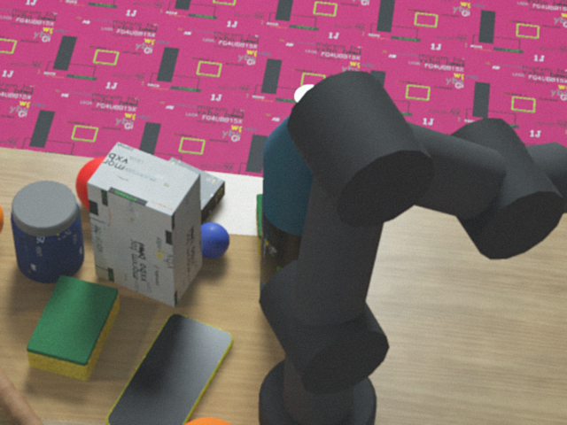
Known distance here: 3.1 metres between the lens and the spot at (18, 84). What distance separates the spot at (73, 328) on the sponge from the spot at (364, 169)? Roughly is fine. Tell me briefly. I get 0.5 metres.
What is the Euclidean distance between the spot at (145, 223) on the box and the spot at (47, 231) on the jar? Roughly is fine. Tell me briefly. I get 0.1 metres.
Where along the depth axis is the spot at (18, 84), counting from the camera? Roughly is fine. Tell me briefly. Depth: 3.1 metres.
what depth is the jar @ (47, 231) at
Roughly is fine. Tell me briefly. It's 1.8 metres away.
